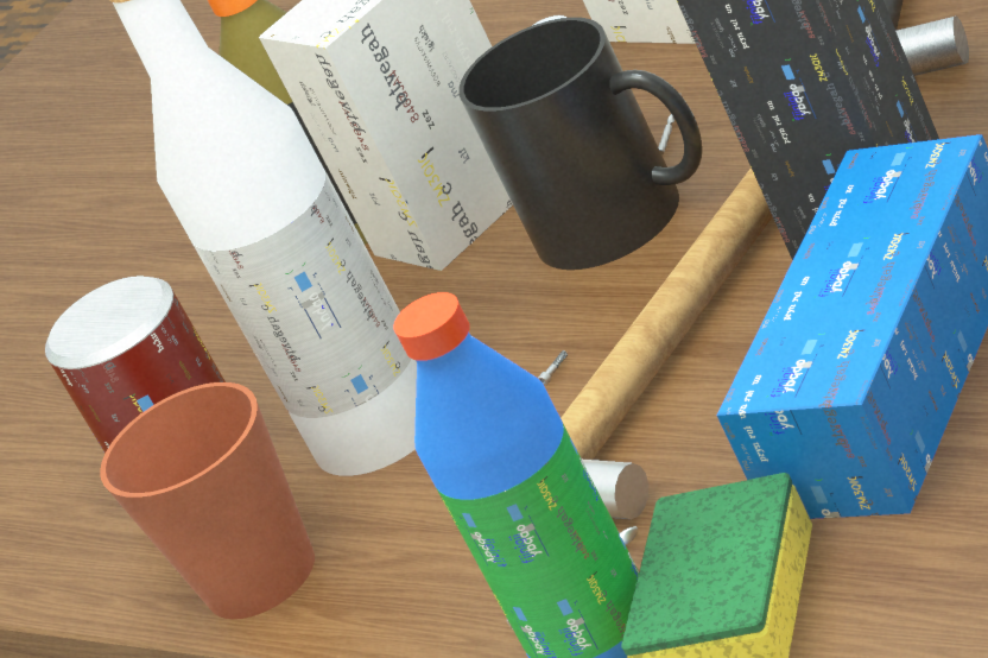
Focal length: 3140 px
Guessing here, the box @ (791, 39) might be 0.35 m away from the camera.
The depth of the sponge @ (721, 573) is 1.38 m.
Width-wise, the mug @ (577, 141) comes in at 0.11 m.
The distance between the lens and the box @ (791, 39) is 1.54 m.
